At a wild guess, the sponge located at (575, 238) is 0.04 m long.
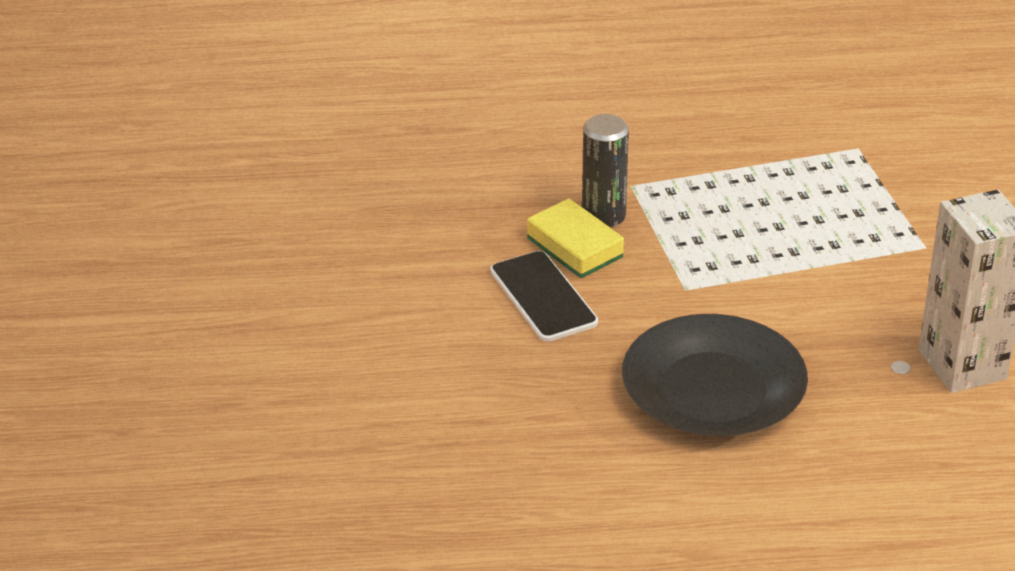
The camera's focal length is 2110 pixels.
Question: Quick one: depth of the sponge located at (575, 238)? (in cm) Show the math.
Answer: Actual size ~ 10.6 cm
Edge pixels: (540, 212), (609, 263)
Size in the image = sqrt((609 - 540)**2 + (263 - 212)**2) = 86 px
Distance from the camera = focal length * actual size / size in the image = 2110 * 10.6 / 86 = 260.1 cm
